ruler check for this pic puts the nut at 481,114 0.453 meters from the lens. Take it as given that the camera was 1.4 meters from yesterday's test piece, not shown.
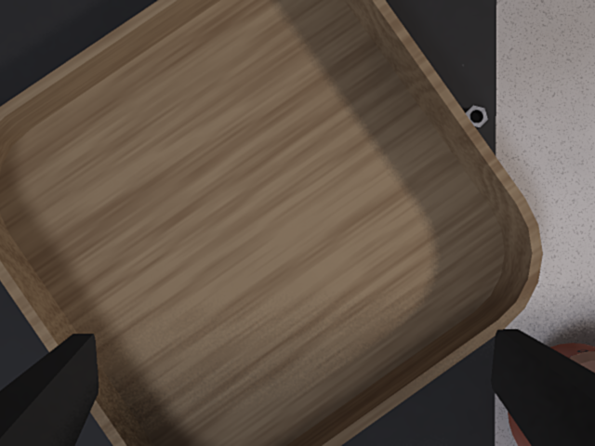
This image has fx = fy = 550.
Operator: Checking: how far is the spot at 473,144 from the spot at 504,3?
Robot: In the real scene, the spot at 473,144 and the spot at 504,3 are separated by 0.142 meters, point to point.
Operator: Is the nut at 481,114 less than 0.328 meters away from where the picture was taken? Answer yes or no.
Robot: No.
